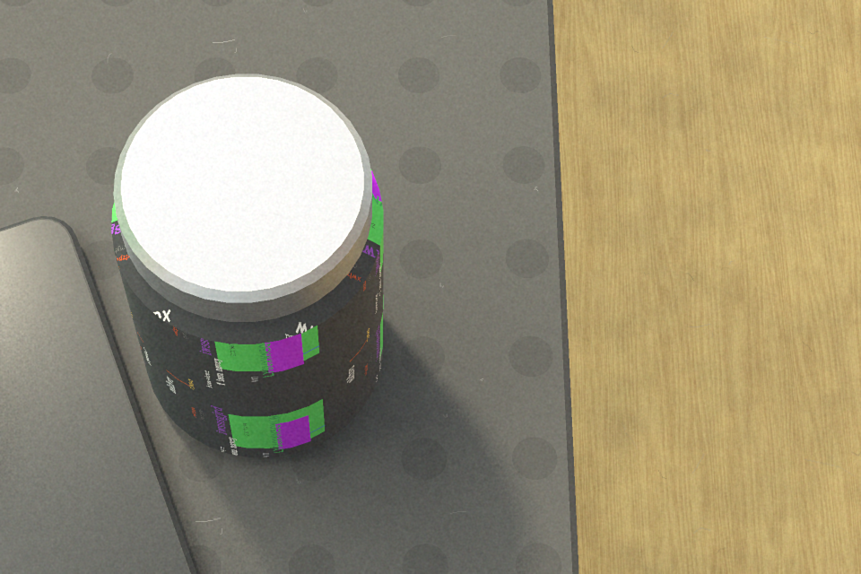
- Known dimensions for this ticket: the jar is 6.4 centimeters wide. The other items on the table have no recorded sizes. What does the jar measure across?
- 6.4 centimeters
